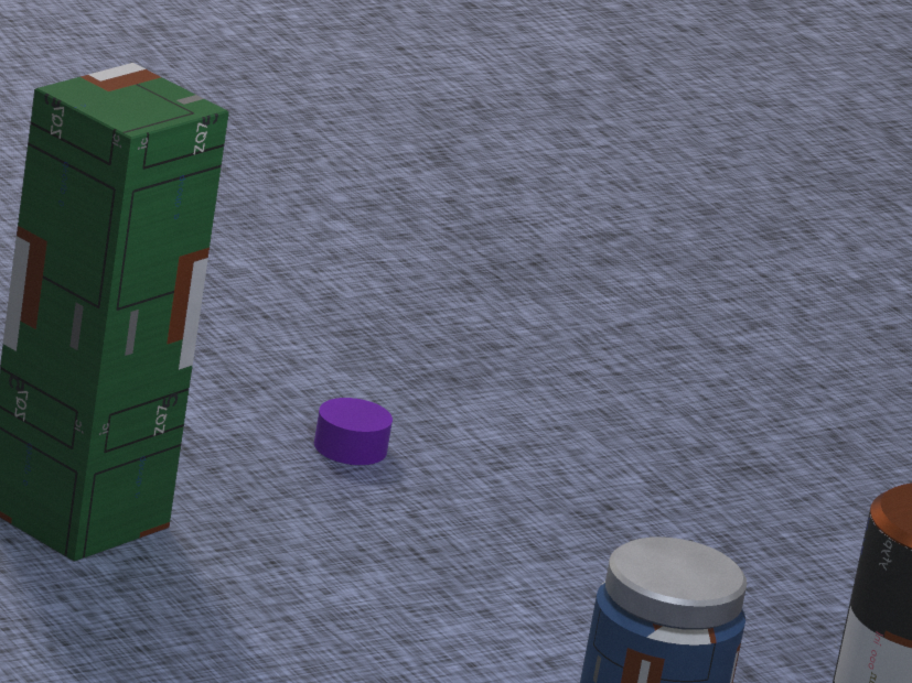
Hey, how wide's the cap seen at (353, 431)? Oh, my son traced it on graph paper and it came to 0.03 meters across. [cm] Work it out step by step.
Real size = 3.0 cm (from the question)
There's nothing to calculate: the width is 3.0 cm.
